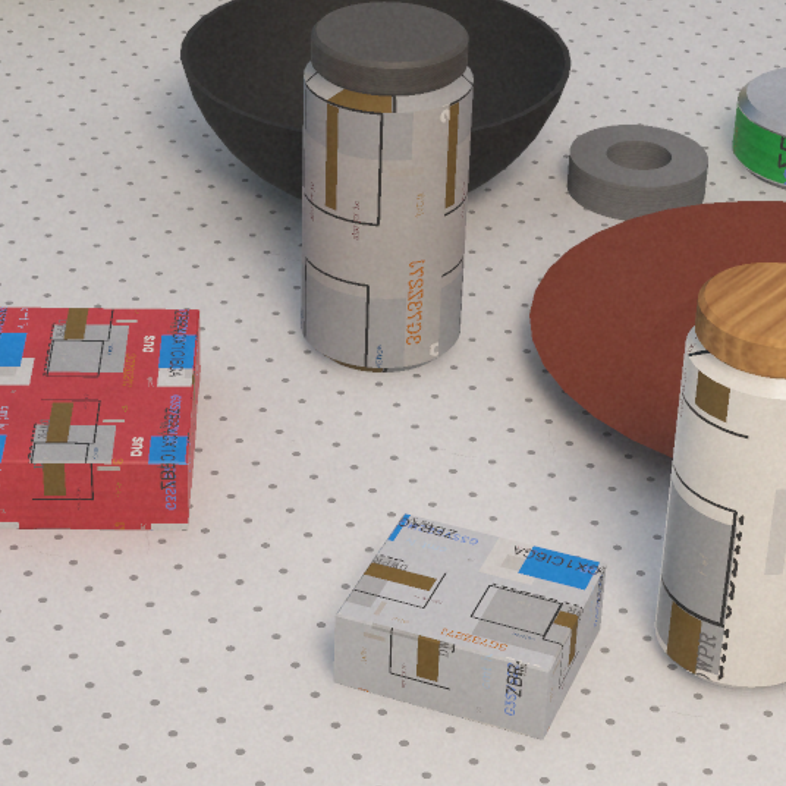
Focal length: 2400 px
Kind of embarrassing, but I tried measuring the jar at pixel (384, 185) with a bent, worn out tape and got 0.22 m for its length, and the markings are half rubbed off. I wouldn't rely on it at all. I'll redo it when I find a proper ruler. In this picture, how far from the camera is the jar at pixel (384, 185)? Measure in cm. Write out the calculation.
Actual size ≈ 15.6 cm
Edges: (383, 371), (389, 2)
Apparent size = √((389 − 383)² + (371 − 2)²) = 369 px
Distance = focal length × actual size ÷ apparent size = 2400 × 15.6 ÷ 369 = 101.5 cm
